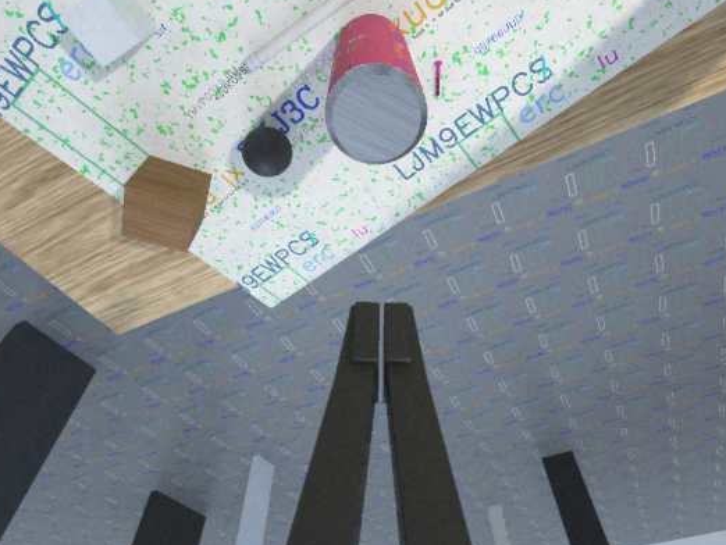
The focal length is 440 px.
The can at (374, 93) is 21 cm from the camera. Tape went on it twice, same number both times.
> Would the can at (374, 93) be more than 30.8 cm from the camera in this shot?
no
